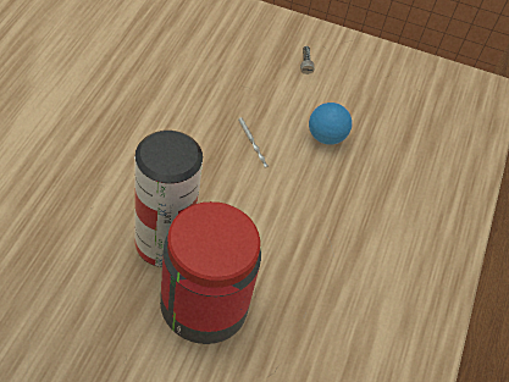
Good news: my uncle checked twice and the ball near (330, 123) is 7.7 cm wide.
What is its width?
Based on your figure, 7.7 cm.
